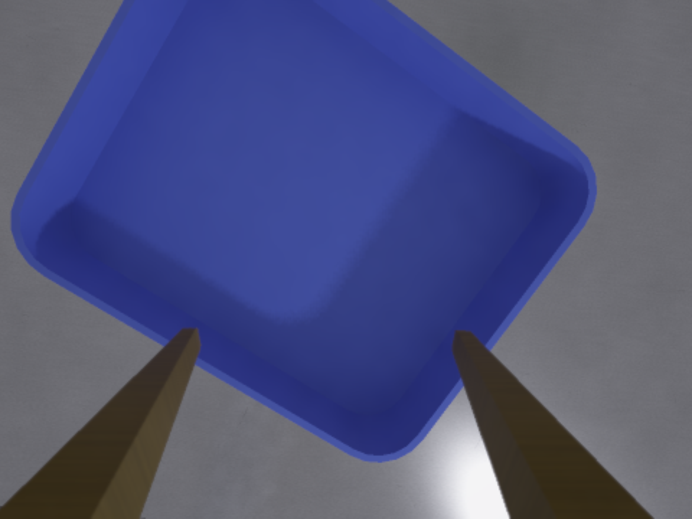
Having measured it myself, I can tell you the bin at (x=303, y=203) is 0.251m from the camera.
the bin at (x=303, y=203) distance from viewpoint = 0.251m.
